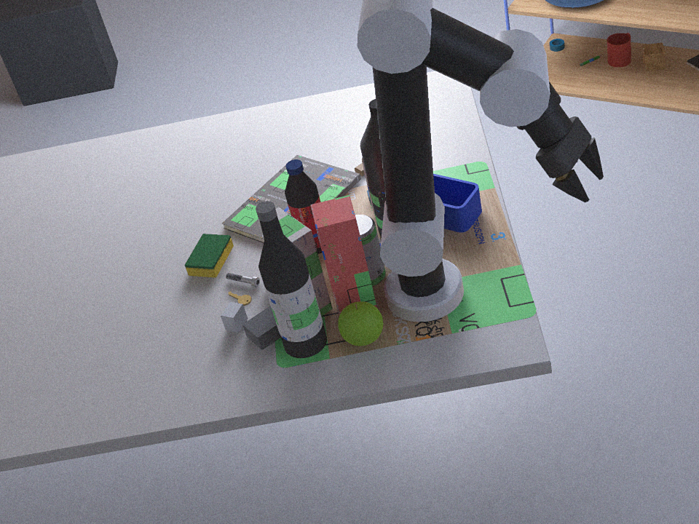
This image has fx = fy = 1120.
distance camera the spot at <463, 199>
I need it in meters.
2.12 m
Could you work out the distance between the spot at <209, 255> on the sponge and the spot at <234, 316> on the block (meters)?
0.2 m
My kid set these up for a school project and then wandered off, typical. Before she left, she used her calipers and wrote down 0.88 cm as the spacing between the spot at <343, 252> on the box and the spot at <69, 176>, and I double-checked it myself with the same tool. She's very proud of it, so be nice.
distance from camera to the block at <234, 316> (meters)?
1.96 m
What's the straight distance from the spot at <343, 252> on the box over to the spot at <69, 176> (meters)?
I think there's been a mix-up: it looks like 0.88 m, not 0.88 cm.
